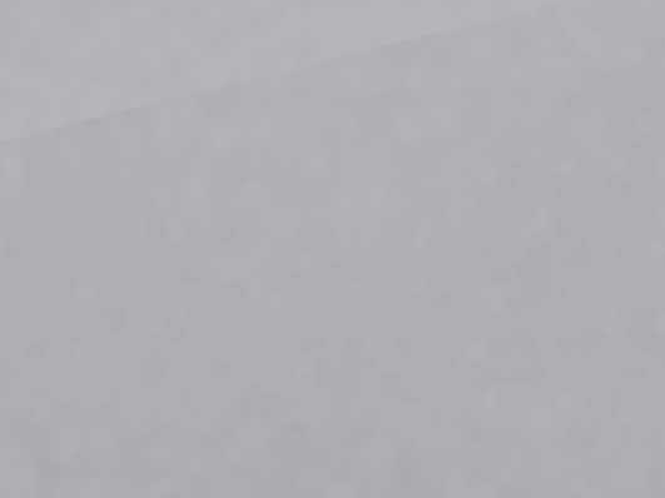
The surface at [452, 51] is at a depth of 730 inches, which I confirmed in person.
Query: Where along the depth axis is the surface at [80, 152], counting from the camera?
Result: Roughly 5.3 inches from the viewpoint.
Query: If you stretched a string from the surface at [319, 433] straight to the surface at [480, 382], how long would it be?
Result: Straight line: 0.4 inches.
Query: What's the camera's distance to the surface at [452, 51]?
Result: 730 inches can't be right. It looks like about 5.4 inches.
